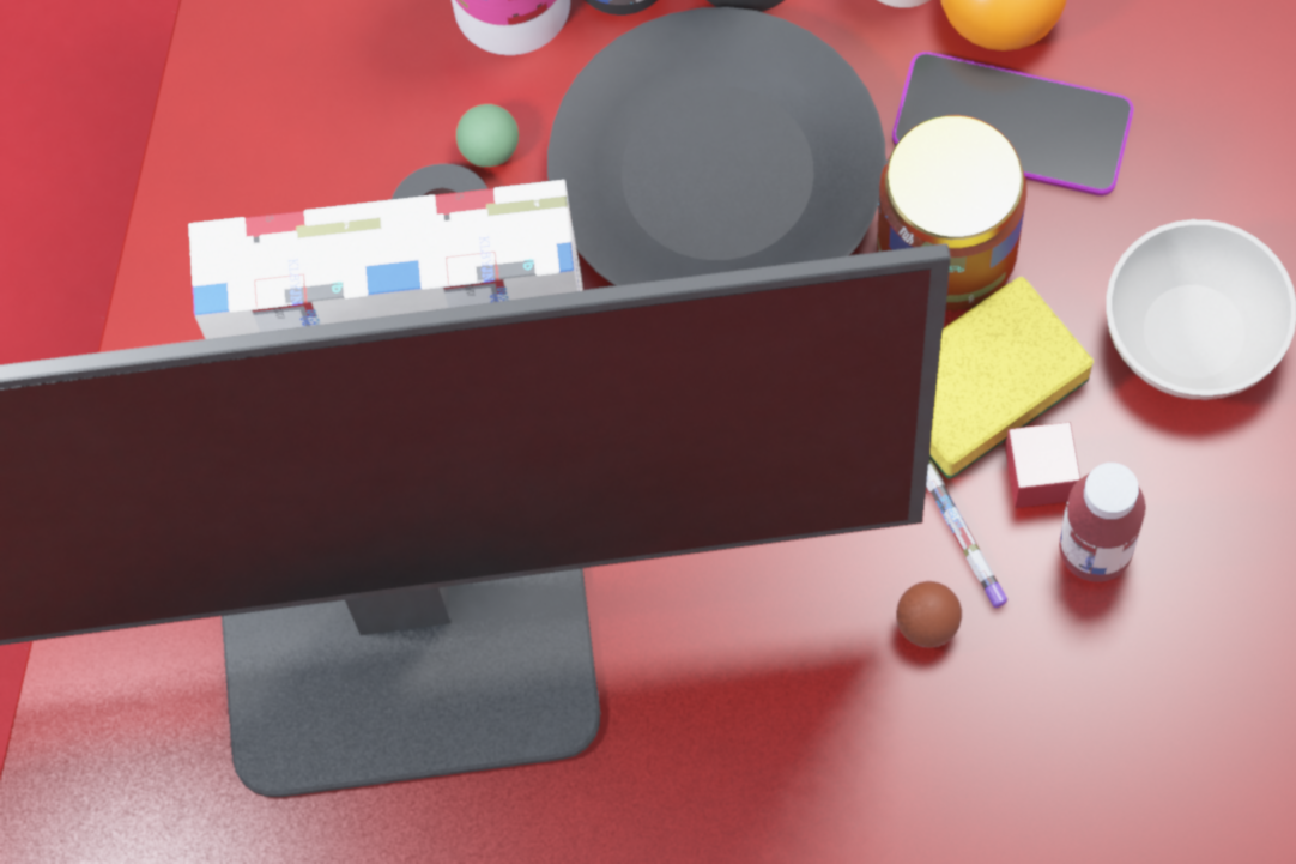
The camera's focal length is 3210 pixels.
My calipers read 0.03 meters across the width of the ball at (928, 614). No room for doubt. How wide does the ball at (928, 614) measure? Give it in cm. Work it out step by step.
Physical size ~ 3.0 cm (from the question)
Answer: 3.0 cm
